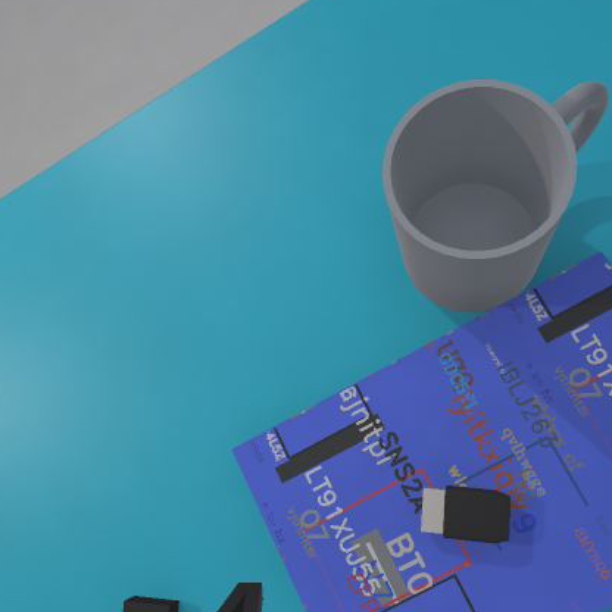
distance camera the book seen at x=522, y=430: Approximately 303 mm
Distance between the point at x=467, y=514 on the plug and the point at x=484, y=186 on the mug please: Approximately 162 mm
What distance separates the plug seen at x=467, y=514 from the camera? Approximately 288 mm
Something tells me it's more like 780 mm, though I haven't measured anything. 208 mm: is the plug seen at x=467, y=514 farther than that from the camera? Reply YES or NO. YES
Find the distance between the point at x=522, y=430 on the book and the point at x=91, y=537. Approximately 226 mm
